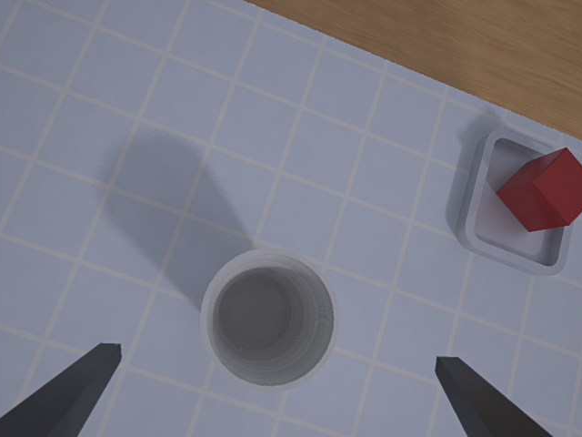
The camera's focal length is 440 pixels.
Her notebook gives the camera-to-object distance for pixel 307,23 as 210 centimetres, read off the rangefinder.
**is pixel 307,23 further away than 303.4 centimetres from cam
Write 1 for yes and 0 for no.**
0

